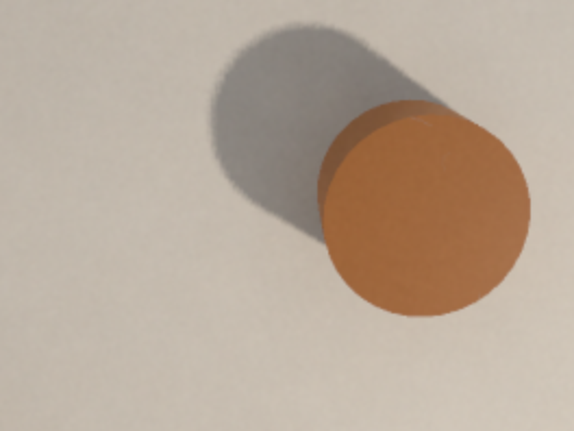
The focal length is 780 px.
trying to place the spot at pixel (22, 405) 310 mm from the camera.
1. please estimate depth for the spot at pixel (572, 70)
about 209 mm
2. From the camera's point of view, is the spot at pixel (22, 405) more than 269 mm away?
no
